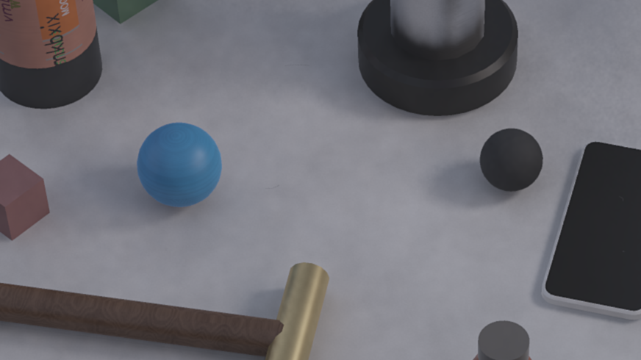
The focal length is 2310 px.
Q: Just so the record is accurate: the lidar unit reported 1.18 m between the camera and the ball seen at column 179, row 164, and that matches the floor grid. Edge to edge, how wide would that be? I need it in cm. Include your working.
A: Distance from the camera ≈ 118.0 cm (your figure)
Edges: (149, 194), (209, 135)
Span in the image = √((209 - 149)² + (194 - 135)²) = 84 px
True span = distance from the camera · span in the image / focal length = 118.0 · 84 / 2310 = 4.3 cm
